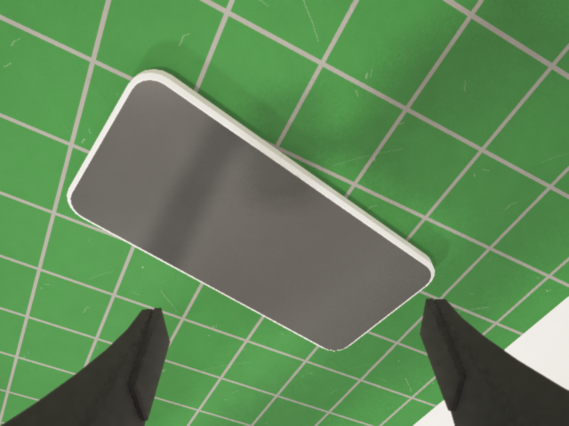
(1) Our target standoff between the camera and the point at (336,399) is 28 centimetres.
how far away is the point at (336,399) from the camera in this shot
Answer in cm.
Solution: 26.7 centimetres
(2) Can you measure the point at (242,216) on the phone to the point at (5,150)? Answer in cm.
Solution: 10.1 centimetres
